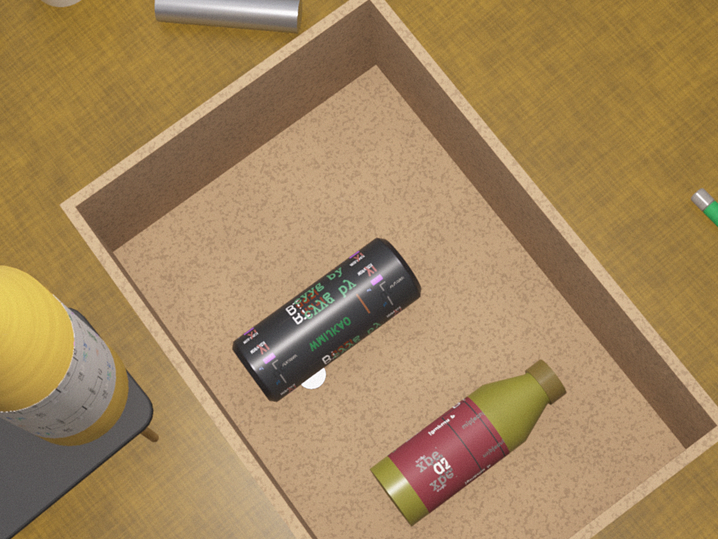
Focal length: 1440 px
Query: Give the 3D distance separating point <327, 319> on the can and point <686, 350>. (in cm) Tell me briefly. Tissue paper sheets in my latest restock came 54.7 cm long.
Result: 26 cm or so.
